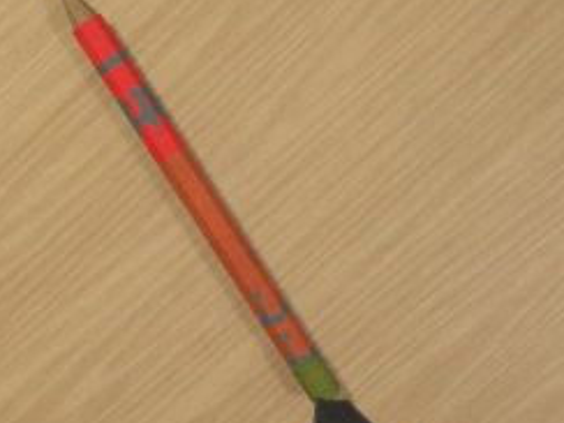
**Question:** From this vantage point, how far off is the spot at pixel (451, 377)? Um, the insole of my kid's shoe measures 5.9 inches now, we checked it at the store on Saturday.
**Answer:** 9.1 inches

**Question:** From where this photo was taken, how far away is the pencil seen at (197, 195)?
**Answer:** 8 inches

